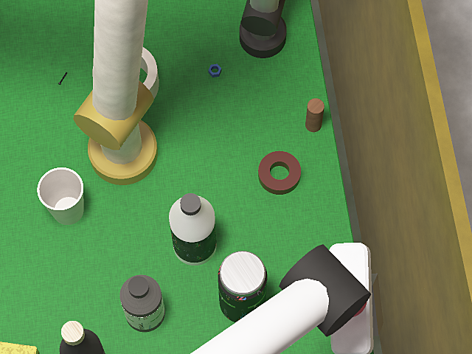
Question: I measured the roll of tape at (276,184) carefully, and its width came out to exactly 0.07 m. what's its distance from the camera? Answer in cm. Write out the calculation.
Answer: Physical size ≈ 7.0 cm (as stated)
Opposite edges: (258, 172), (300, 172)
Size in pixels = 300 − 258 = 42 px
Focal length ≈ 1250 px
Depth = focal length × physical size / size in pixels = 1250 × 7.0 / 42 = 208.3 cm
